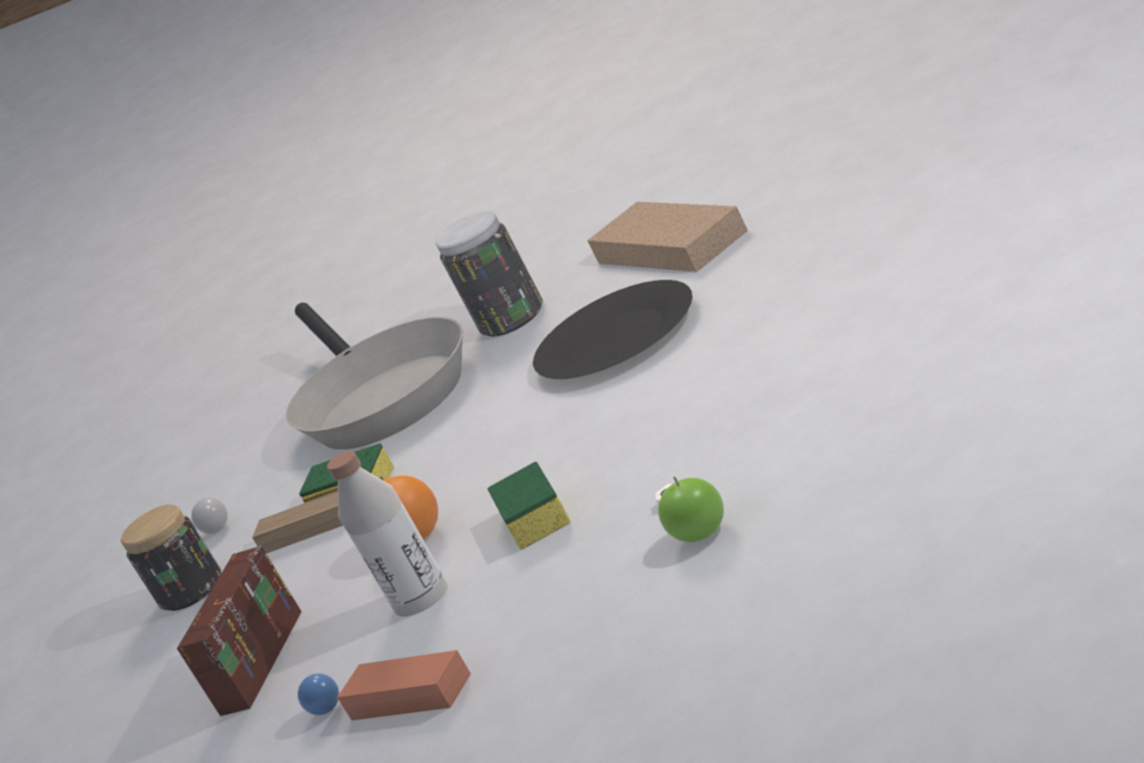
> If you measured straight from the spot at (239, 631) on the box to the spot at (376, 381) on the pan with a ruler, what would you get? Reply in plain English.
roughly 0.62m
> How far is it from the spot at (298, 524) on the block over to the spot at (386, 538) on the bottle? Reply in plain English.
It's about 0.32m.
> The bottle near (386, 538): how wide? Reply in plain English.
Around 0.06m across.
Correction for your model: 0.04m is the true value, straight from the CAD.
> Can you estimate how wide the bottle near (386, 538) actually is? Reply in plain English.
It's 0.04m, as stated.
